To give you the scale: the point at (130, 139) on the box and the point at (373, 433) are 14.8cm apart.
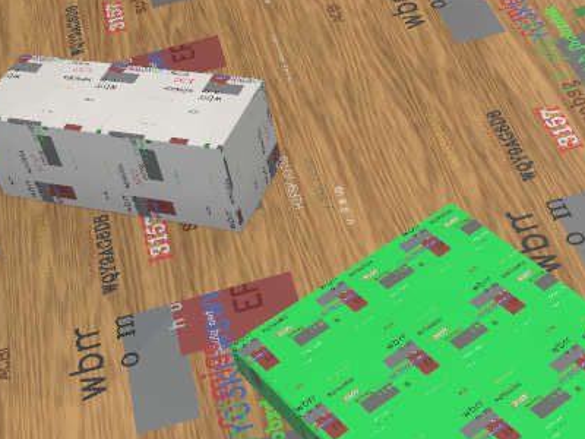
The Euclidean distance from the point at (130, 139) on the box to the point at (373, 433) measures 14.8cm.
